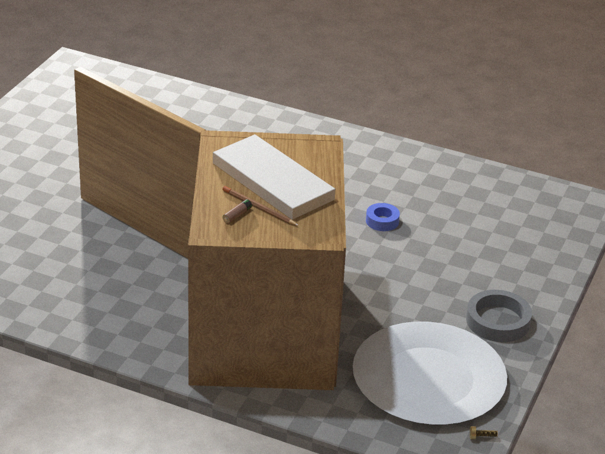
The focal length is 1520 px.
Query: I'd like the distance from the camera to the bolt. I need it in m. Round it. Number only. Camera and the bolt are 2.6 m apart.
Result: 2.6
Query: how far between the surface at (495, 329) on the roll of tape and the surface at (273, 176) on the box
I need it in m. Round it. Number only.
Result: 0.5
